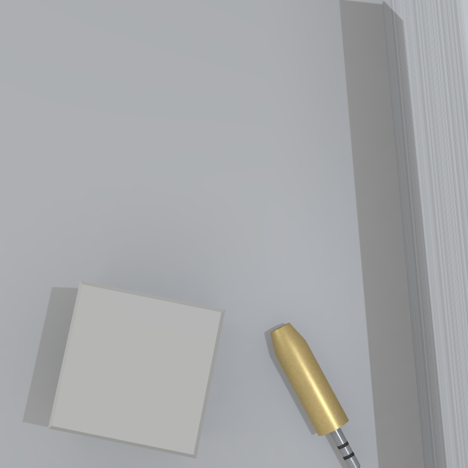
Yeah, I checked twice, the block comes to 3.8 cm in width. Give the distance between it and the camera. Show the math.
Physical size ≈ 3.8 cm (from the question)
Edge pixels: (64, 354), (210, 384)
Size in the image = √((210 - 64)² + (384 - 354)²) = 149 px
Focal length ≈ 850 px
Distance from the camera = focal length · physical size / size in the image = 850 · 3.8 / 149 = 21.7 cm
